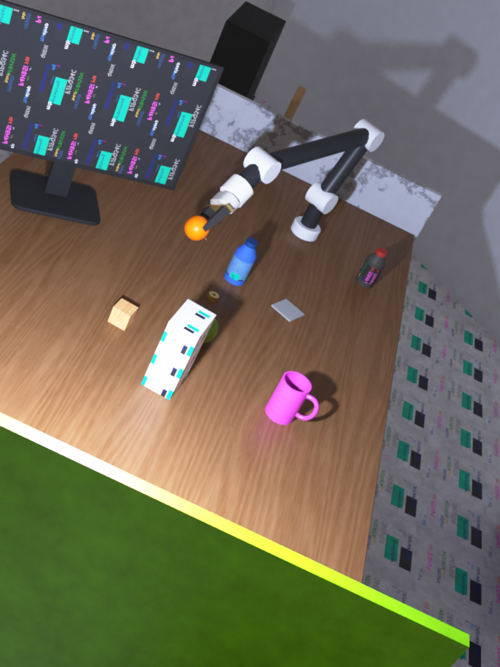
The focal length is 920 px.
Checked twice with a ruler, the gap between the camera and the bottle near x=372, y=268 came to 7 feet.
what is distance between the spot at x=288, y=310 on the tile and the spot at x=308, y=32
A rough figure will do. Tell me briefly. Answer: 10 feet
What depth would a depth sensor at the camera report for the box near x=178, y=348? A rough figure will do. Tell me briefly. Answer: 5 feet from the camera.
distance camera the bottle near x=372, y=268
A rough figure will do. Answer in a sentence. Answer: The depth is 7 feet.
